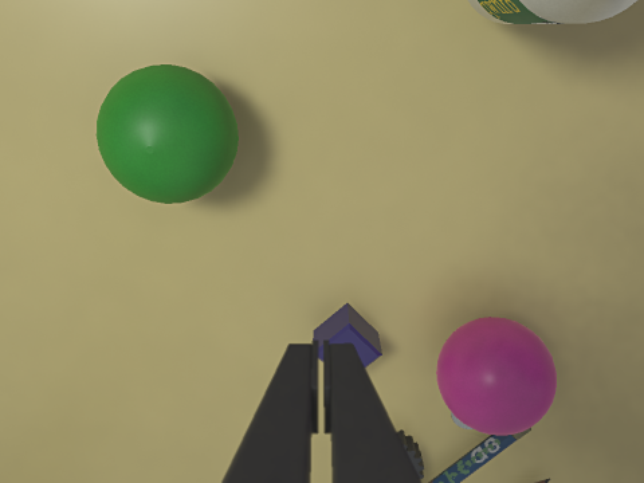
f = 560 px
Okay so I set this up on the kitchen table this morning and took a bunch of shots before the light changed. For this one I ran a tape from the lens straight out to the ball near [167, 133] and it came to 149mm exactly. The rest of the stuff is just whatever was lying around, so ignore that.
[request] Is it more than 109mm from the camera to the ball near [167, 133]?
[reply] yes
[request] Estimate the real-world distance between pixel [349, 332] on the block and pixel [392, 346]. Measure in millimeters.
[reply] 31mm
